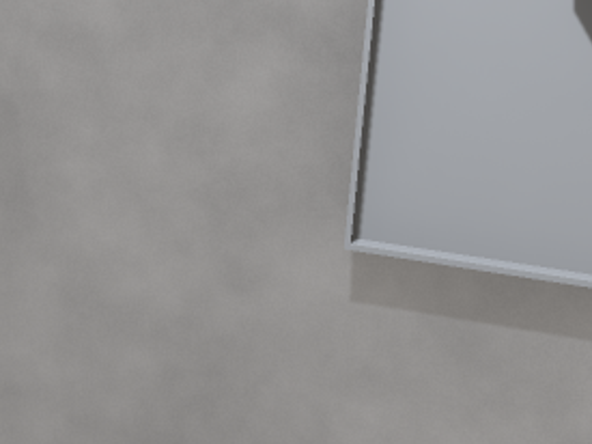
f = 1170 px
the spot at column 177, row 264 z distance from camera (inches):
17
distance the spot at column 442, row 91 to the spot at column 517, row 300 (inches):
3
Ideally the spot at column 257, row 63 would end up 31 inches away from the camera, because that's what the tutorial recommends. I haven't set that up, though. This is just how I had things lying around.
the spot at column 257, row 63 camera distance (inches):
16
